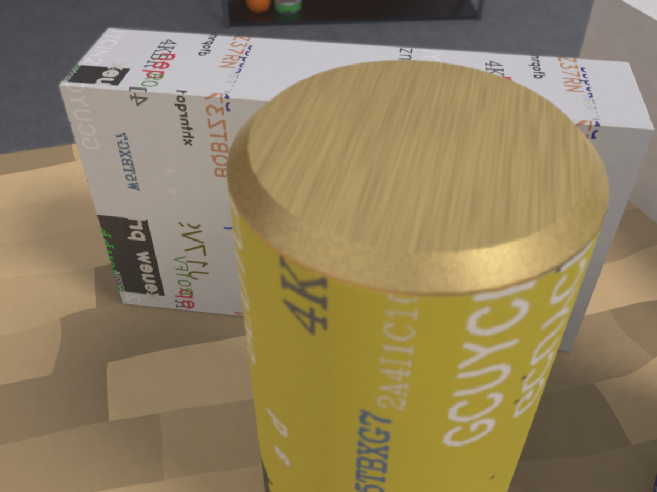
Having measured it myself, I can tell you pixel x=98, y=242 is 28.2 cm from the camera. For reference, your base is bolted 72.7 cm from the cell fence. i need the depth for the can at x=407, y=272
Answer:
roughly 9.7 cm
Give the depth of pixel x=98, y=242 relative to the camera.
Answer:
28.2 cm
